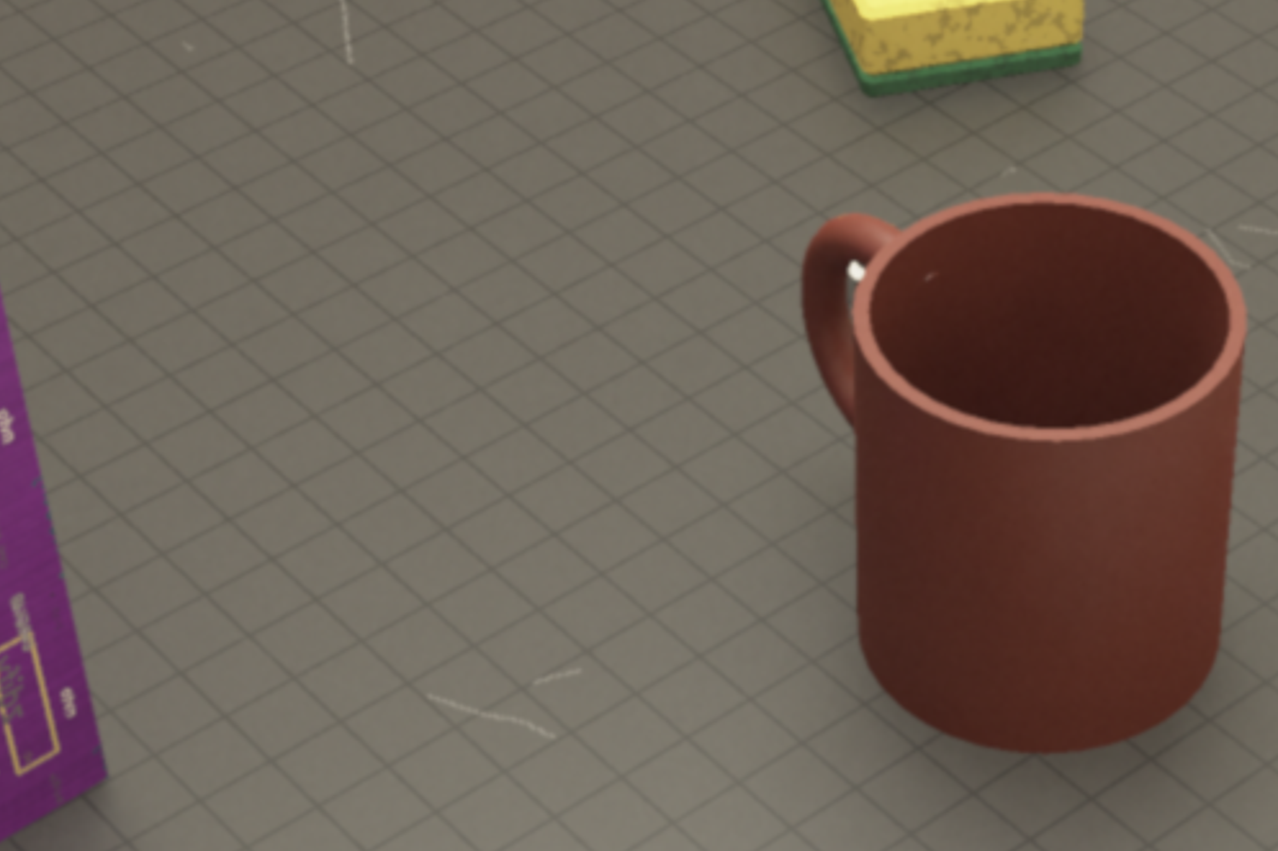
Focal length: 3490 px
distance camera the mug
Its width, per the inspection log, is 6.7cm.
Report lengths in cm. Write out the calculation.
Actual size = 6.7 cm (from the question)
Endpoints: (857, 495), (1235, 450)
Apparent size = sqrt((1235 - 857)^2 + (495 - 450)^2) = 381 px
Depth = focal length * actual size / apparent size = 3490 * 6.7 / 381 = 61.4 cm
